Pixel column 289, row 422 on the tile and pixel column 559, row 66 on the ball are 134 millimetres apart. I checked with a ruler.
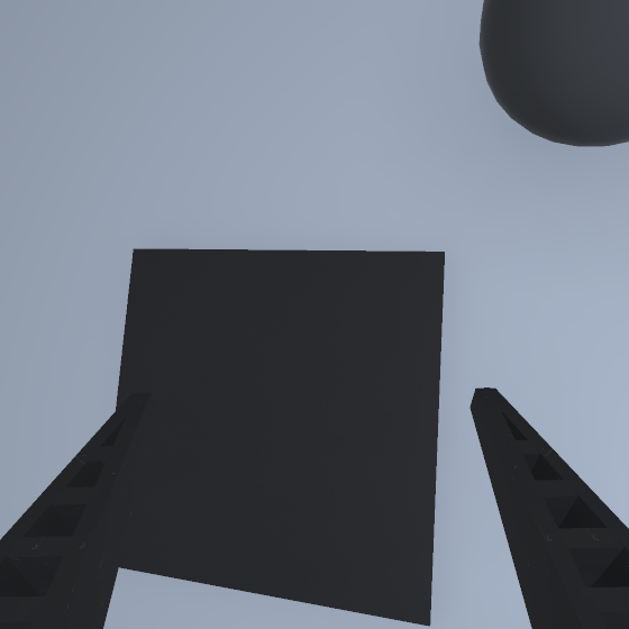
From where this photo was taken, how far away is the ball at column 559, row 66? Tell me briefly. That's 120 millimetres.
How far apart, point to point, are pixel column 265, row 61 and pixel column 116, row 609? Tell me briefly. Straight line: 228 millimetres.
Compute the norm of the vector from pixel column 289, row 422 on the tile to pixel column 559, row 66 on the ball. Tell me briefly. The answer is 134 millimetres.
